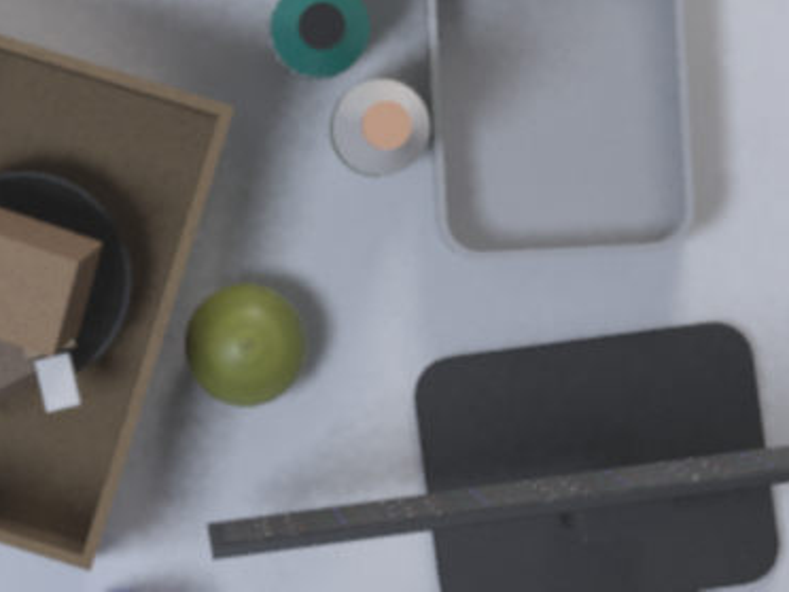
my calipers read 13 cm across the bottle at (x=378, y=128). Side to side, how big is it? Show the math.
True size = 13.0 cm (as stated)
Answer: 13.0 cm
